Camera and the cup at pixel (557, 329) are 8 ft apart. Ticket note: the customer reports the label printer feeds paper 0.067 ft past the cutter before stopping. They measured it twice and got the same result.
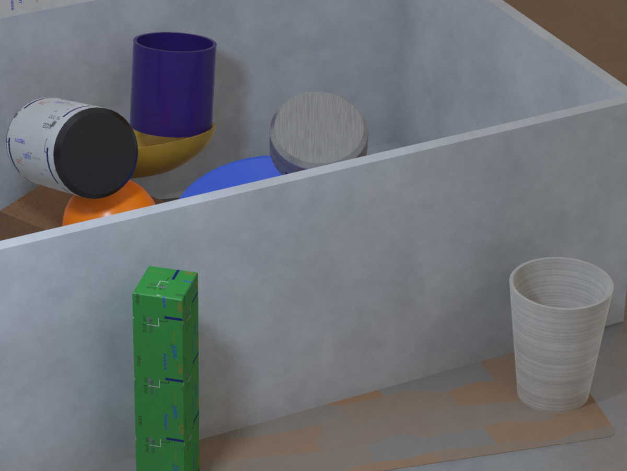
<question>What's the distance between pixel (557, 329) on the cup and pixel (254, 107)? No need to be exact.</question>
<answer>2 ft</answer>
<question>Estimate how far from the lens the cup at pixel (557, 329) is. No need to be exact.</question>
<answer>Using the given value, 8 ft.</answer>
